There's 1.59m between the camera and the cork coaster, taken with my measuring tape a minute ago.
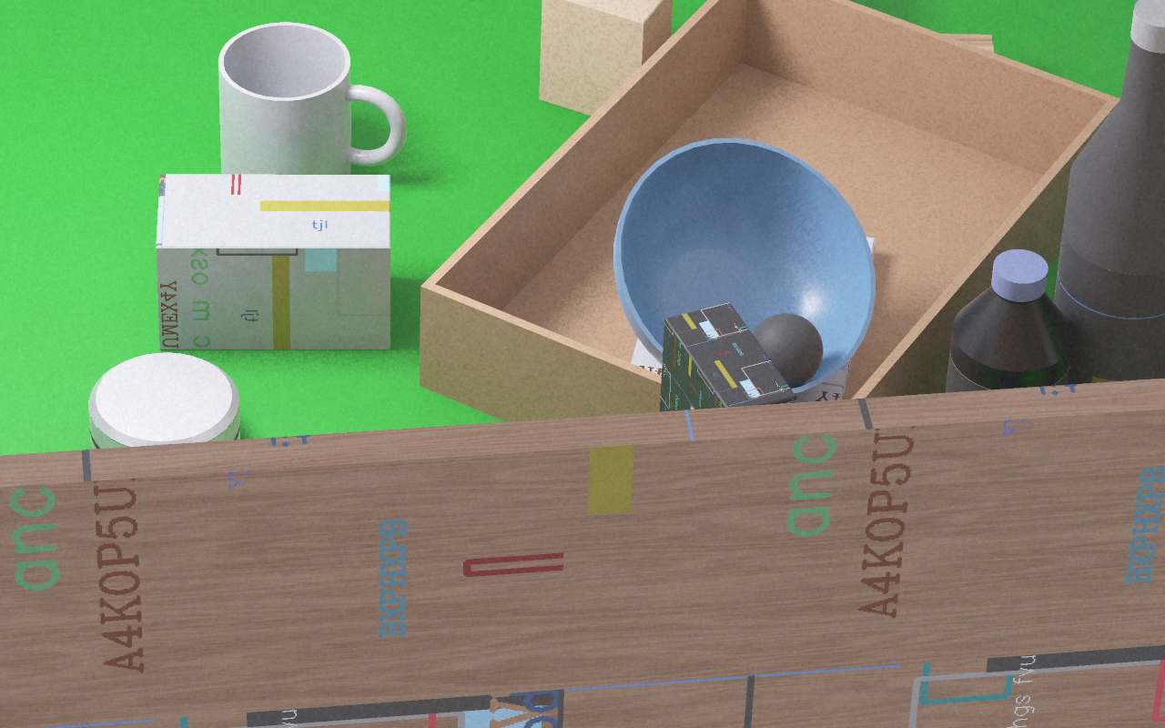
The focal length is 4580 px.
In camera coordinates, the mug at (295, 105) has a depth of 2.73m.
